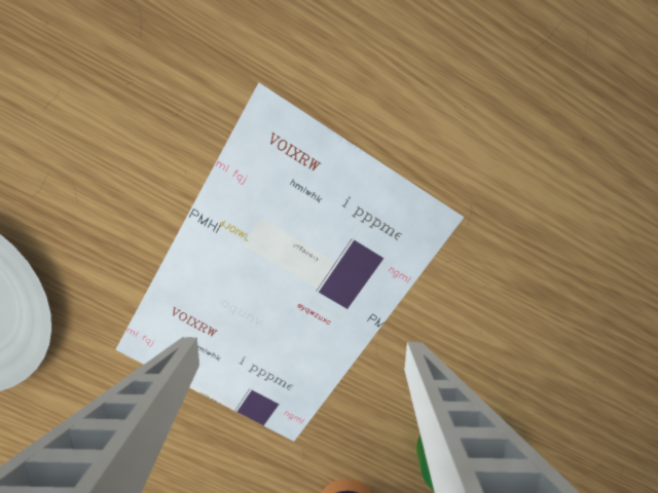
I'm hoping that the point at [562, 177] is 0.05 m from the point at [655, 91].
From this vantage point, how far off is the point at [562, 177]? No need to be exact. 0.35 m
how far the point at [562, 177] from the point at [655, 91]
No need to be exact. 0.09 m
